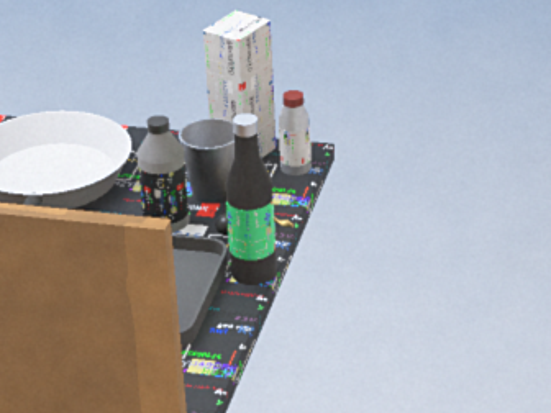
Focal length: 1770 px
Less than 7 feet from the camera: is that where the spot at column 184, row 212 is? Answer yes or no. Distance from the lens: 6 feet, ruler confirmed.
yes
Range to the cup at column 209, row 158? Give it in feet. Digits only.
6
